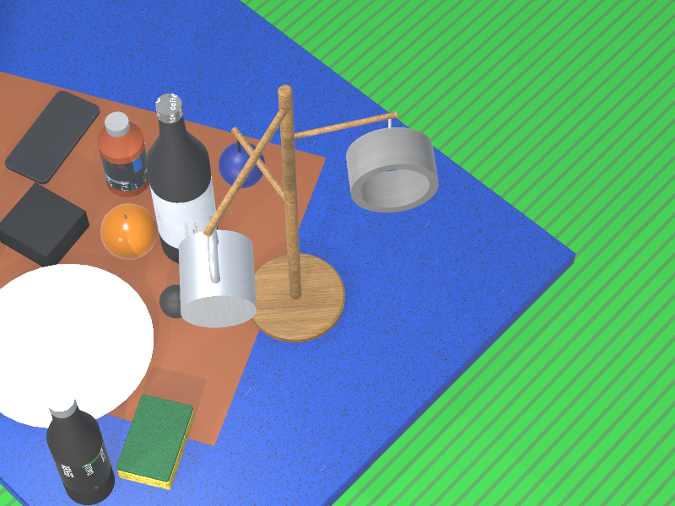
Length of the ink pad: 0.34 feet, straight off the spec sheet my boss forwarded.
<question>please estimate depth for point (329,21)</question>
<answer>10.7 feet</answer>
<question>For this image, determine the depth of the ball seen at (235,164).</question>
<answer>6.3 feet</answer>
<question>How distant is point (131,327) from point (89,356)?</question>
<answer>0.2 feet</answer>
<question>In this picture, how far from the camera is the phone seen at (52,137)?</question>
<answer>7.1 feet</answer>
